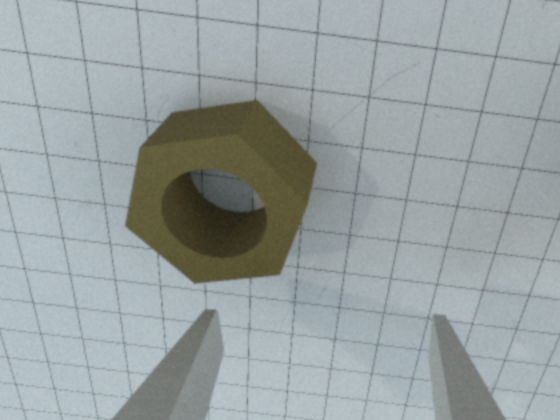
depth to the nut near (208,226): 140 millimetres
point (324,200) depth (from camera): 141 millimetres
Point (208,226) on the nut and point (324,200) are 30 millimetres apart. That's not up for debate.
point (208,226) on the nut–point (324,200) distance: 30 millimetres
